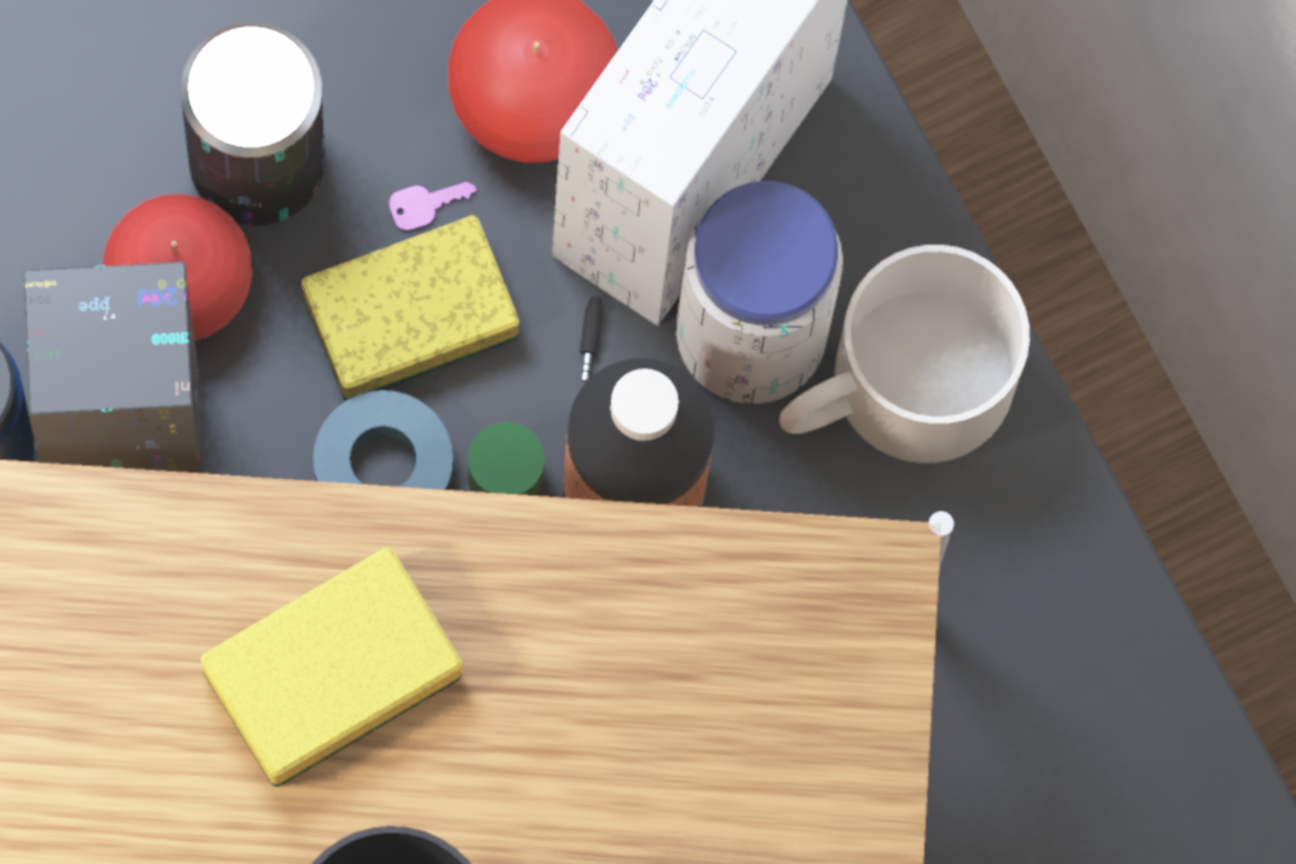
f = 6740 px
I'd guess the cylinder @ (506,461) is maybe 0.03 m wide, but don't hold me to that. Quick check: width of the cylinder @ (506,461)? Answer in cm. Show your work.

Distance from the camera ≈ 320.0 cm
Opposite edges: (468, 455), (543, 460)
Size in pixels = √((543 - 468)² + (460 - 455)²) = 75 px
Real size = distance from the camera × size in pixels / focal length = 320.0 × 75 / 6740 = 3.6 cm
